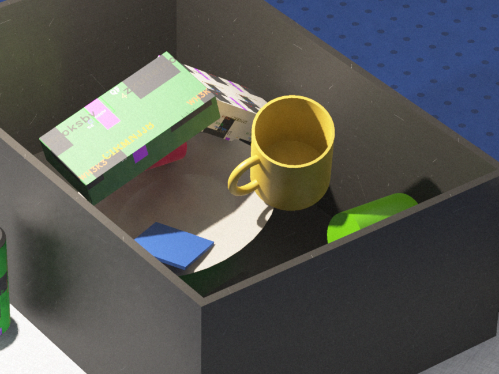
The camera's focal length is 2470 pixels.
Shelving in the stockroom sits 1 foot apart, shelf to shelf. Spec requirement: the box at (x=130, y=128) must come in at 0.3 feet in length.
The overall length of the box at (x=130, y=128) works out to 0.6 feet.
